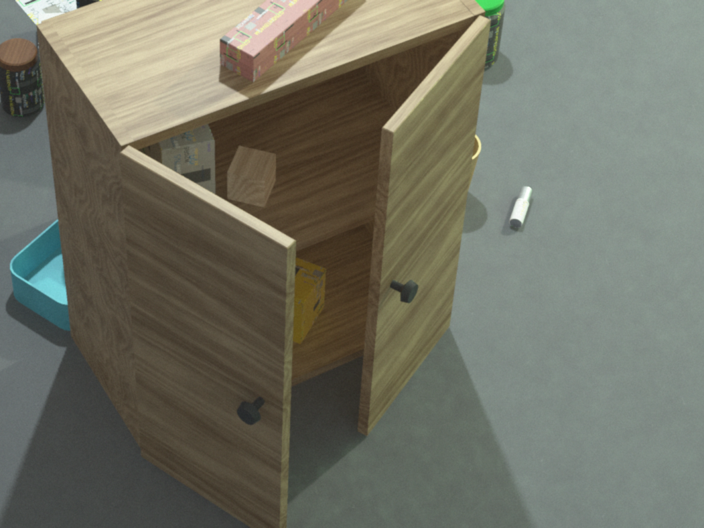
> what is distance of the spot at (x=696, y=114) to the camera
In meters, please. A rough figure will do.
2.7 m
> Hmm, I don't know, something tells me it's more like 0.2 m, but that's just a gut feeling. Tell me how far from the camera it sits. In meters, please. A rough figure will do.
2.7 m
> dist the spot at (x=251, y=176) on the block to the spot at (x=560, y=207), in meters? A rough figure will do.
0.6 m
